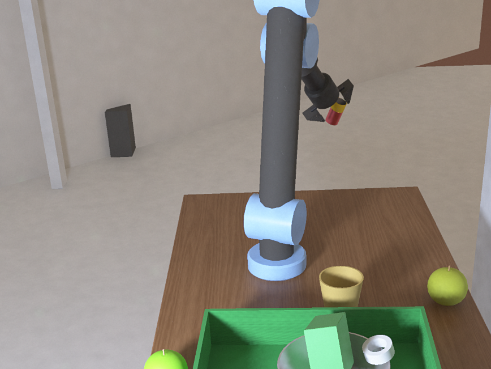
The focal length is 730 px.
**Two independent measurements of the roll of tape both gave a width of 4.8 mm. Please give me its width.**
It looks closer to 4.8 cm, so I'd double-check that 4.8 mm.

